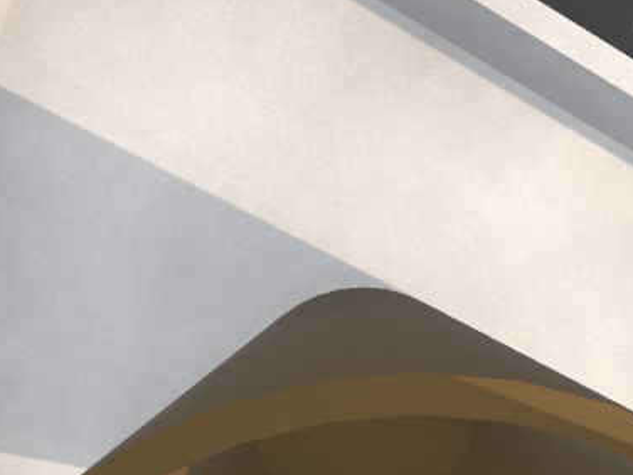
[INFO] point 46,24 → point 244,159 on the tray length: 4.4 cm
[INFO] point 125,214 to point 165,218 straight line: 0.8 cm
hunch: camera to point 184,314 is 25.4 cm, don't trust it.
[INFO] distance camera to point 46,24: 11.3 cm
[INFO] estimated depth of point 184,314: 11.9 cm
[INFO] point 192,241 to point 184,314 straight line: 1.6 cm
